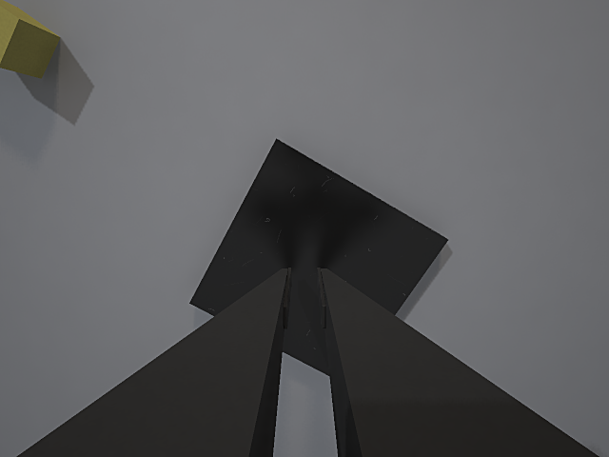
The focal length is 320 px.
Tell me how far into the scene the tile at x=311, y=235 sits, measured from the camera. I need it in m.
Maybe 0.134 m.
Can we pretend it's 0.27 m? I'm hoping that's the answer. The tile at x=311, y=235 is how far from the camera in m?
0.134 m.
